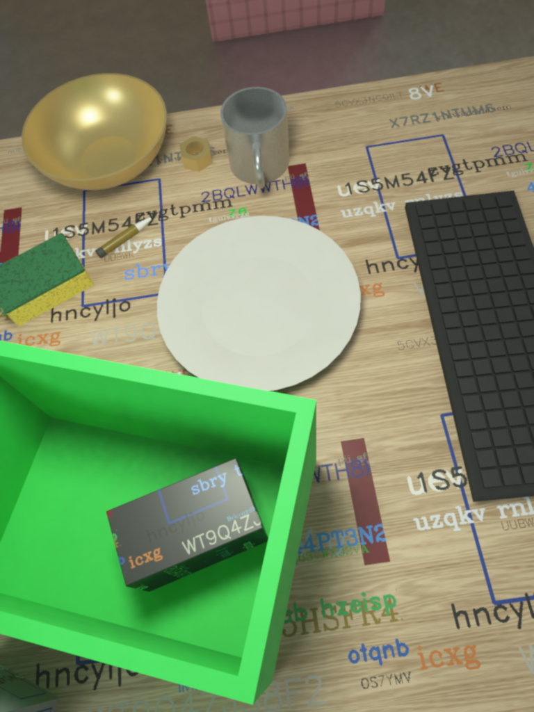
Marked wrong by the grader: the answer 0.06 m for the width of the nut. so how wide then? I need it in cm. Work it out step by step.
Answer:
Depth: about 74.5 cm
Opposite edges: (181, 156), (211, 151)
Apparent size = sqrt((211 - 181)^2 + (156 - 151)^2) = 30 px
Focal length: about 580 px
True size = depth * apparent size / focal length = 74.5 * 30 / 580 = 3.9 cm
